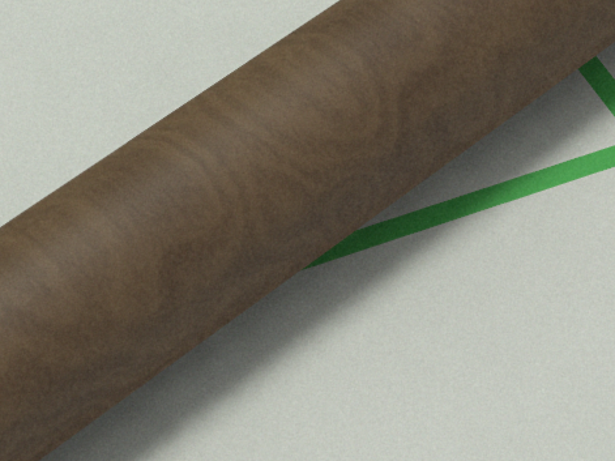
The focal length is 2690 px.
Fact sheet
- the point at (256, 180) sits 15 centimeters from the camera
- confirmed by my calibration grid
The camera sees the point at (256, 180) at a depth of 15 centimeters.
